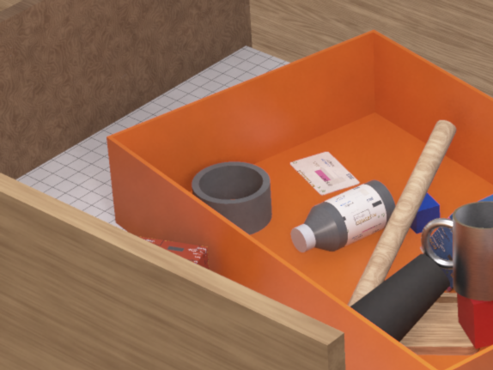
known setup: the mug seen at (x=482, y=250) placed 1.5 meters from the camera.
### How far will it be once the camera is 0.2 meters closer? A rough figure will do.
1.3 meters

